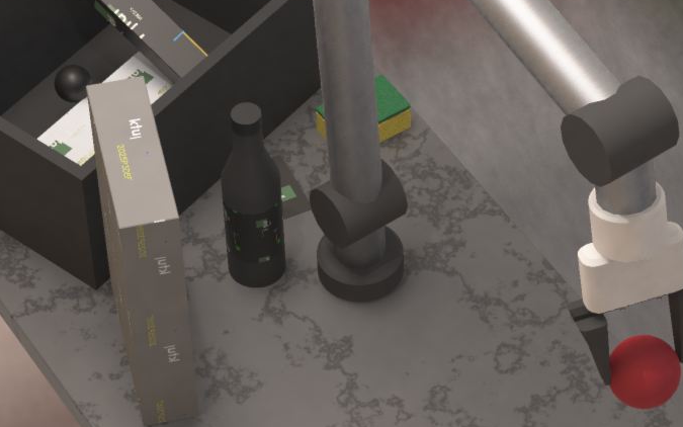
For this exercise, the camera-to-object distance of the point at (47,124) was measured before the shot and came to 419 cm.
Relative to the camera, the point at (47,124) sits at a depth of 419 cm.
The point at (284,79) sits 414 cm from the camera.
